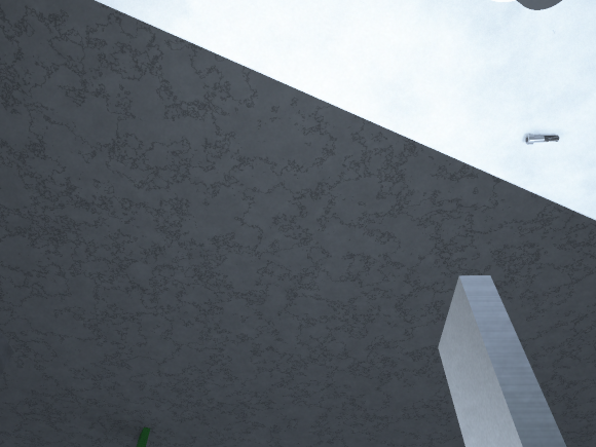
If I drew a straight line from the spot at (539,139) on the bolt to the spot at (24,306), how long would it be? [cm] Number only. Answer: 192.4
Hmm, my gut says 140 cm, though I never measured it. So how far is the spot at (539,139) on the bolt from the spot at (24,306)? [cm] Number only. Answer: 192.4
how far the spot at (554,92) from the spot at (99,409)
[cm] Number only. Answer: 246.6
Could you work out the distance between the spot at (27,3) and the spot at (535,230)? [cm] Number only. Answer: 158.6
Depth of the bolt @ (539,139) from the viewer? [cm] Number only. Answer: 41.7
